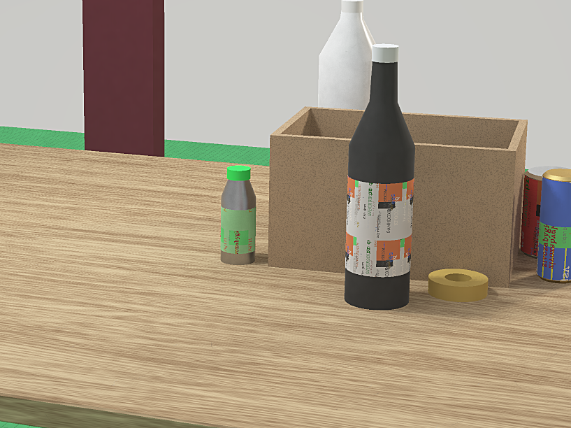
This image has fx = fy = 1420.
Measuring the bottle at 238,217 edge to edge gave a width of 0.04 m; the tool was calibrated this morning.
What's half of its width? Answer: 0.02 m
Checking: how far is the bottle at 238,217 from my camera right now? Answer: 1.65 m
